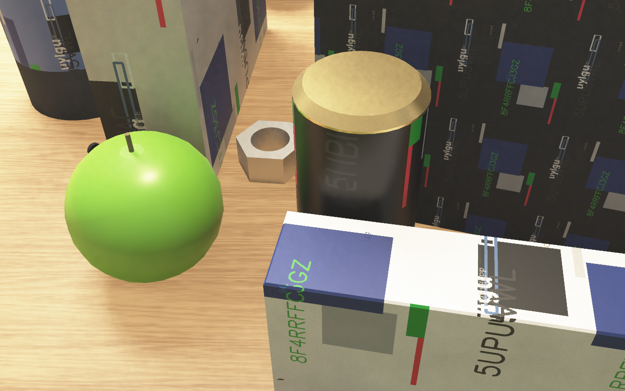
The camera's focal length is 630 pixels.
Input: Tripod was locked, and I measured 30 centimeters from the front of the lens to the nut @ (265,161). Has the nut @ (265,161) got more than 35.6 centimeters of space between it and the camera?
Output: No
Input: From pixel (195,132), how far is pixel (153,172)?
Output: It comes to 5.3 centimeters.
